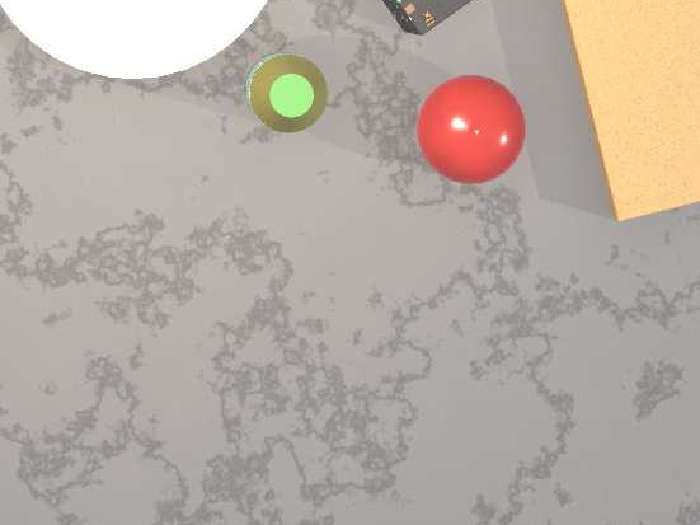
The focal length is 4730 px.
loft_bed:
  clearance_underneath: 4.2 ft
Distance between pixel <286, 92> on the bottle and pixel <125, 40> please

0.5 ft

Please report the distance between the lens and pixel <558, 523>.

11.2 ft

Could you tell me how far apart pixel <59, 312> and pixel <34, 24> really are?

0.7 ft

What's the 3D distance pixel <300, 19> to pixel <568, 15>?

0.6 ft

